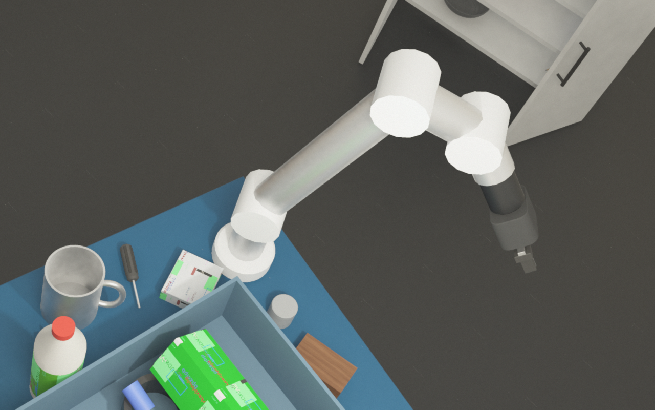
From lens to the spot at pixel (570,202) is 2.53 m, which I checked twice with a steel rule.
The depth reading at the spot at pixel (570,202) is 2.53 m.
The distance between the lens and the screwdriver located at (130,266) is 1.39 m.
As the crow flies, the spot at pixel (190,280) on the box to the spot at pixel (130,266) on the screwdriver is 0.08 m.
